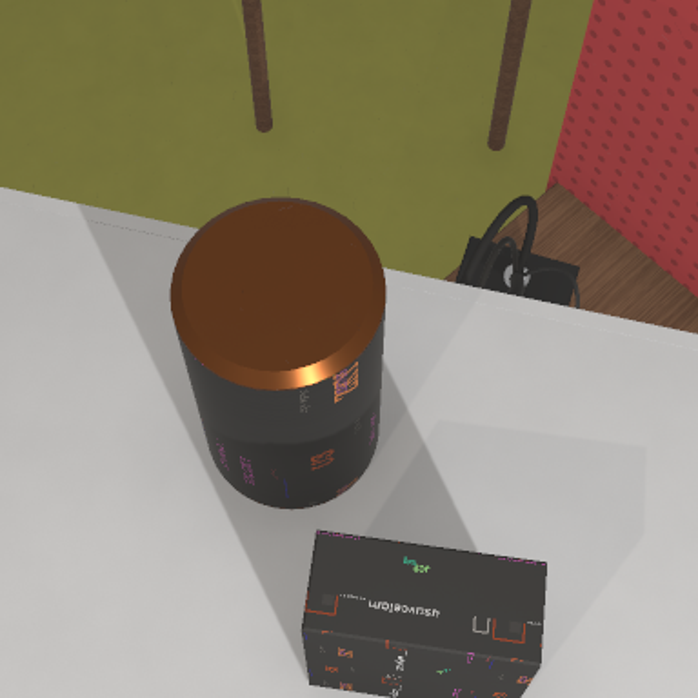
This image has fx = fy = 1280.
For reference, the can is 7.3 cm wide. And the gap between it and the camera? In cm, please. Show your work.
True size = 7.3 cm, as given
Edges: (182, 352), (382, 352)
Size in pixels = 382 - 182 = 200 px
Depth = focal length * true size / size in pixels = 1280 * 7.3 / 200 = 46.7 cm
